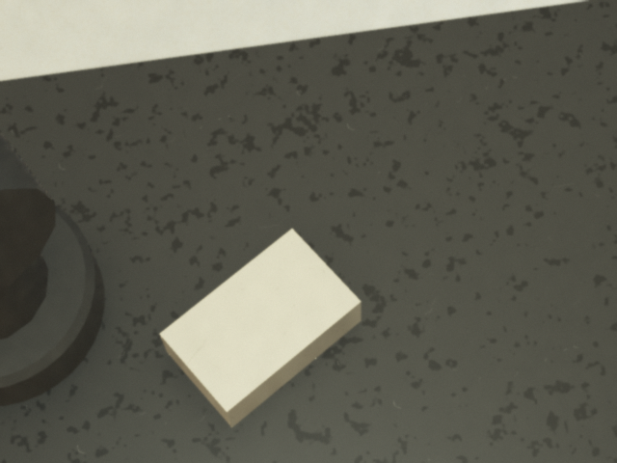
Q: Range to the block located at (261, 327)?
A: Depth: 0.66 m.
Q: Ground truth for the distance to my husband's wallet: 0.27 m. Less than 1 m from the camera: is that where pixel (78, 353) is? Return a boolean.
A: True
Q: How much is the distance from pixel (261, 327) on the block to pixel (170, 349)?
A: Somewhere around 0.05 m.
